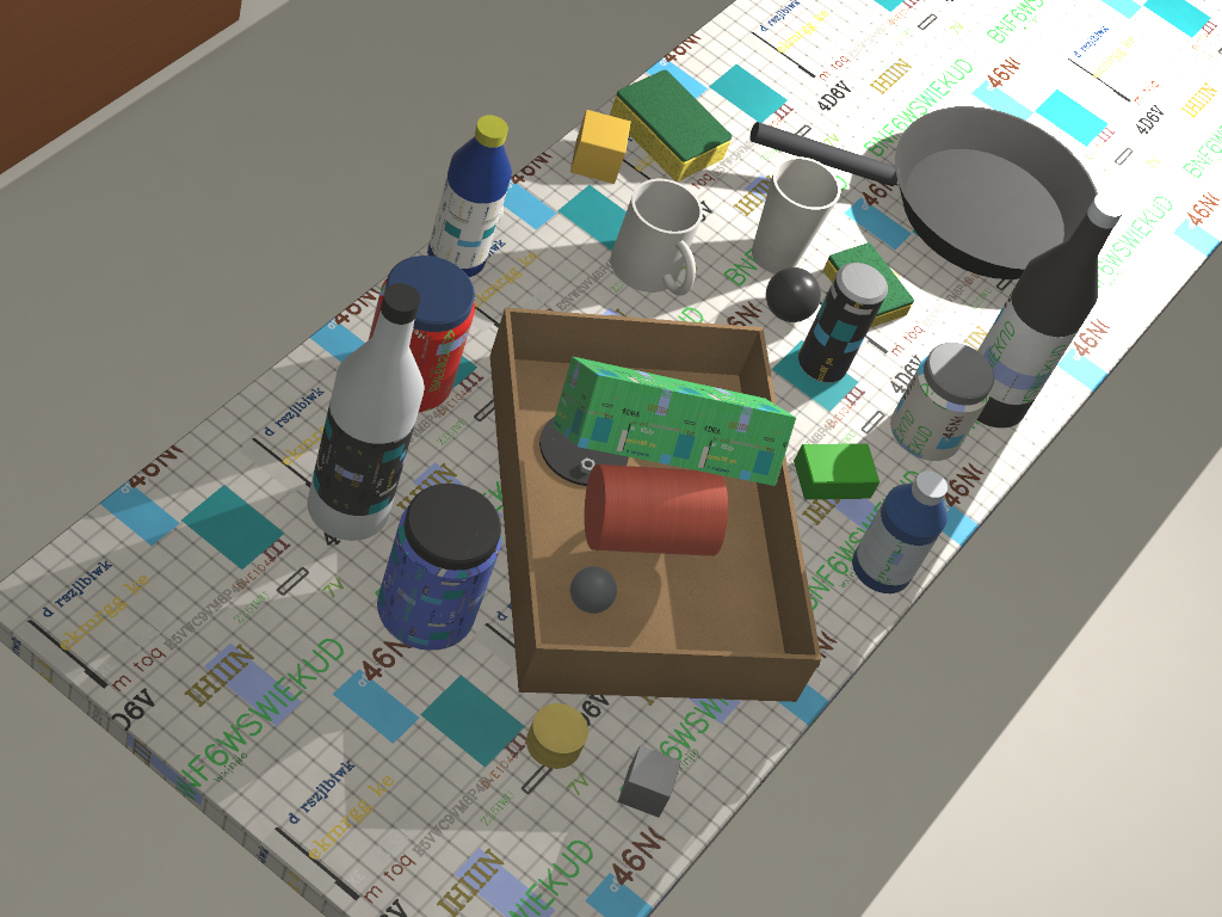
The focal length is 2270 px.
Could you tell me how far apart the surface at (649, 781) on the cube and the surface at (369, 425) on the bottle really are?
0.39 meters
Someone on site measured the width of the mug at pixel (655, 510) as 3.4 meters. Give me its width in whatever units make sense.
Roughly 0.08 meters. The 3.4 meters figure must have the wrong number or unit.
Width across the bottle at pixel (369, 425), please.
0.07 meters
